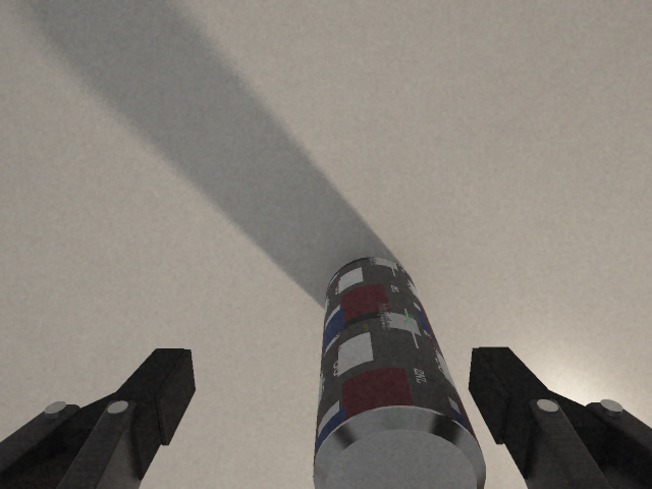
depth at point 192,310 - 26cm
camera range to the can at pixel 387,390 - 12.9cm
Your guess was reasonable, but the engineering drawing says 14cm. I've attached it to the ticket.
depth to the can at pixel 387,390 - 14cm
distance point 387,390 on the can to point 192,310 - 18cm
